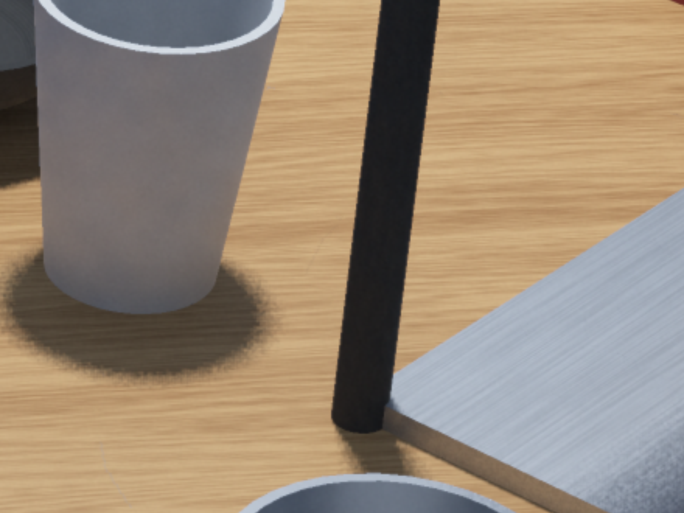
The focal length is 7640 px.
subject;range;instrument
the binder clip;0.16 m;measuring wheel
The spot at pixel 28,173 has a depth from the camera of 2.05 m.
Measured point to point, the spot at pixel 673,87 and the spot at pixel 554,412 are 0.19 m apart.
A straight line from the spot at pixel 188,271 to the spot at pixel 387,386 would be 0.07 m long.
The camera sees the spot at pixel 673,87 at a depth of 2.13 m.
